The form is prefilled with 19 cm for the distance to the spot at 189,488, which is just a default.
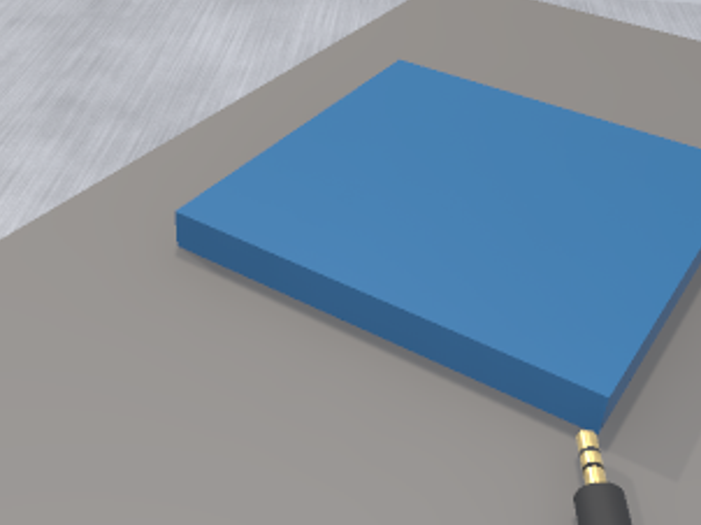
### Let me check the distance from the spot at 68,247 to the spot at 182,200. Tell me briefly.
Looks like 3.1 cm.

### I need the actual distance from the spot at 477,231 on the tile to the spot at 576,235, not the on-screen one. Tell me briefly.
approx 2.2 cm

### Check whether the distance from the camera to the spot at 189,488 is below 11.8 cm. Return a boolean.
False

